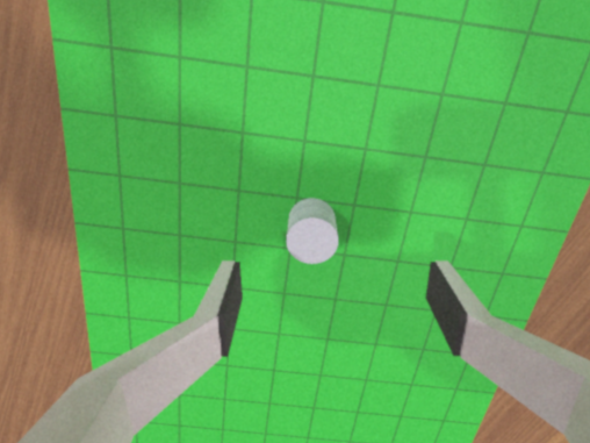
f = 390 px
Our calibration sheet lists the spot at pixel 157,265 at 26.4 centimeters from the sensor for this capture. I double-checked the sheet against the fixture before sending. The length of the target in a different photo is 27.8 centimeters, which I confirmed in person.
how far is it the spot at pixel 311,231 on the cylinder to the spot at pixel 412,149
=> Roughly 7.7 centimeters.
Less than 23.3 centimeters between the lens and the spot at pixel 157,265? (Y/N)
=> N.
